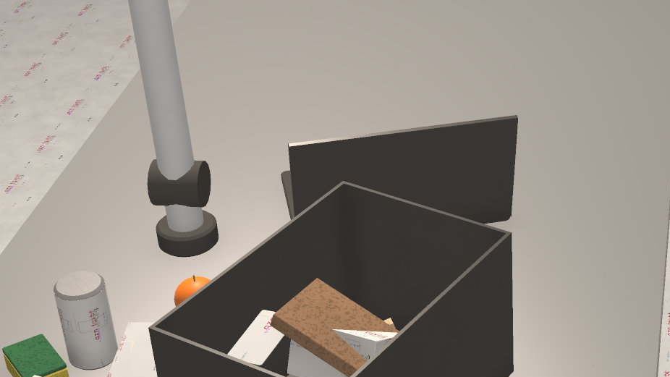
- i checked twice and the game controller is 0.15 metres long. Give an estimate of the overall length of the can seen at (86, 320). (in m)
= 0.13
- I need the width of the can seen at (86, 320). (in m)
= 0.06
